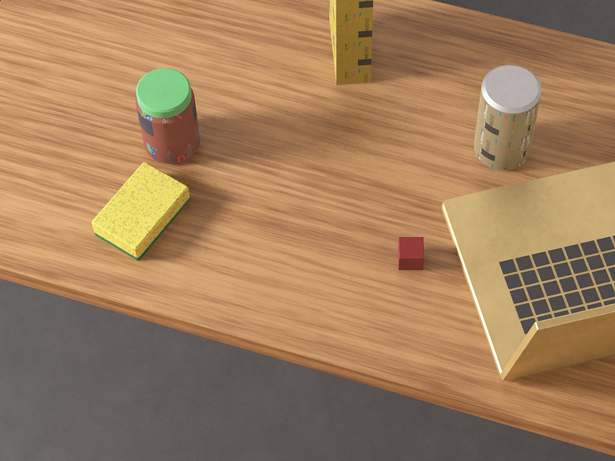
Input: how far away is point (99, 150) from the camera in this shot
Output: ~1.79 m
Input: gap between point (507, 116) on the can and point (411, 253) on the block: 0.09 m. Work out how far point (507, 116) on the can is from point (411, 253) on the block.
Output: 0.09 m
